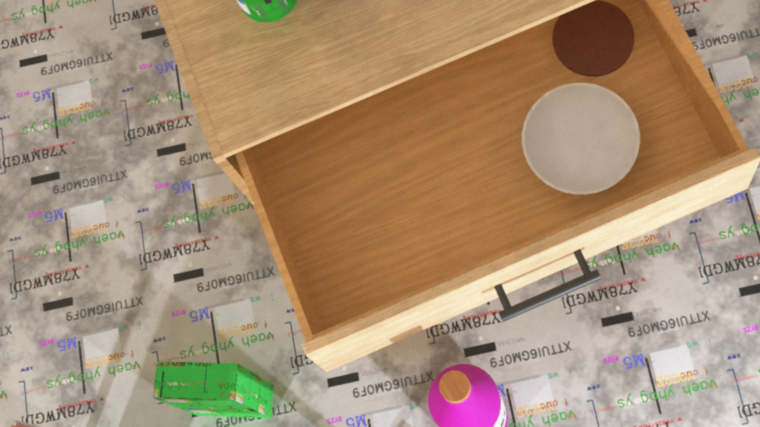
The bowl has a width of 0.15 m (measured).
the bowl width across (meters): 0.15
